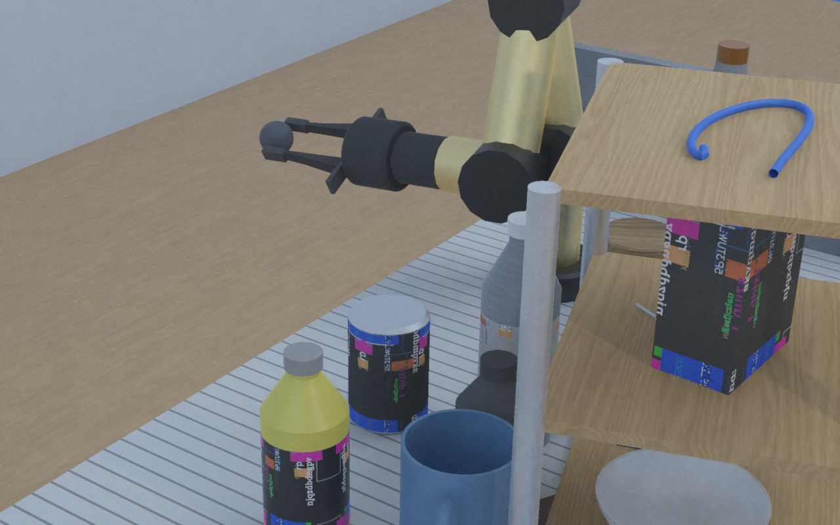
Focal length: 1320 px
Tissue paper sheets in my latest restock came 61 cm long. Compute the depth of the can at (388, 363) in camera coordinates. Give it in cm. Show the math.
Actual span ≈ 7.2 cm
Opposite edges: (348, 364), (428, 364)
Apparent span = 428 - 348 = 80 px
Depth = focal length × actual span / apparent span = 1320 × 7.2 / 80 = 118.8 cm
